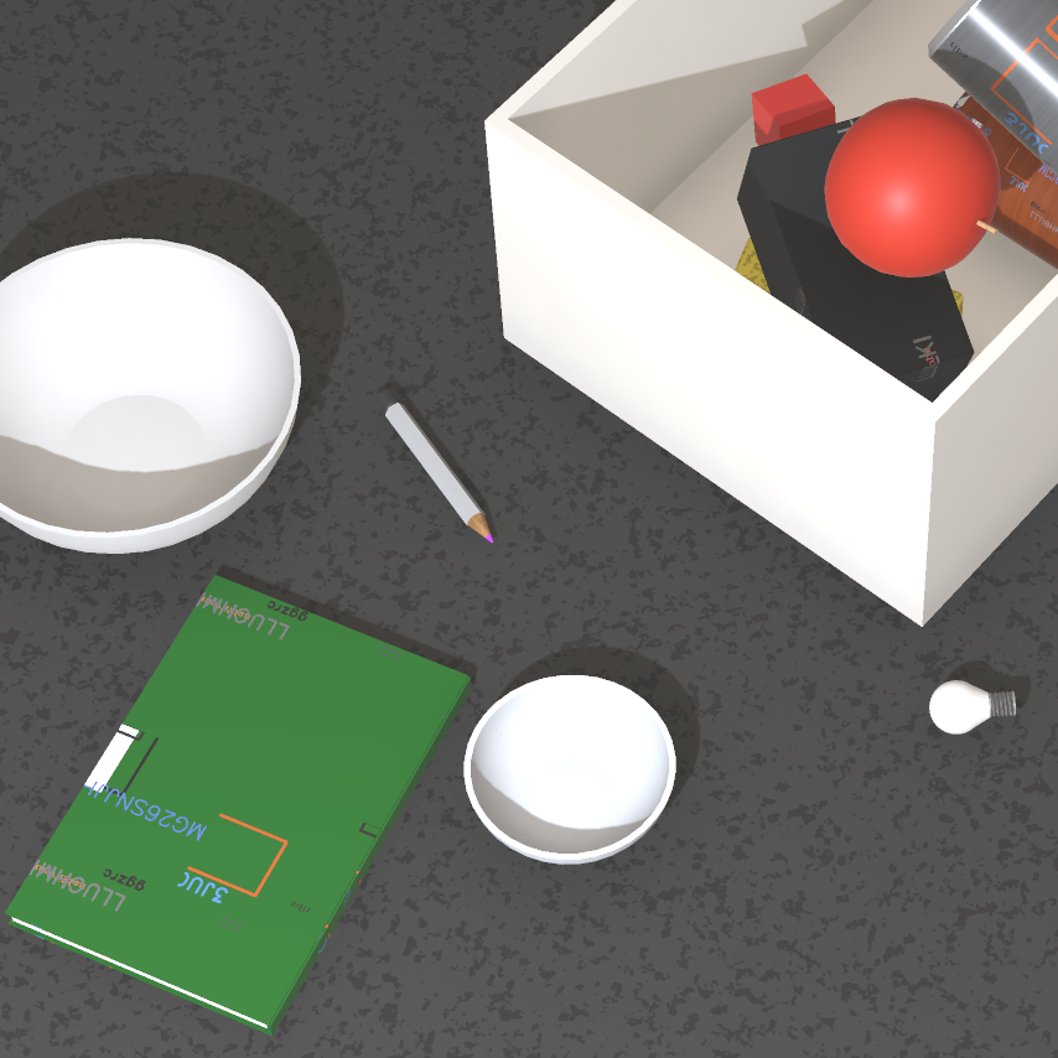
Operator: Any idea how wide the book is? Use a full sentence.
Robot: The physical width of the book comes out to 0.14 metres.
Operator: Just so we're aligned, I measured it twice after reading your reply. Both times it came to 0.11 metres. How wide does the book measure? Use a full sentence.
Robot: The book has a width of 0.11 metres.
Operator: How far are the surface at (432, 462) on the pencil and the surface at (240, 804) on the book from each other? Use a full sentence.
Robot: The vector from the surface at (432, 462) on the pencil to the surface at (240, 804) on the book has a length of 0.16 metres.
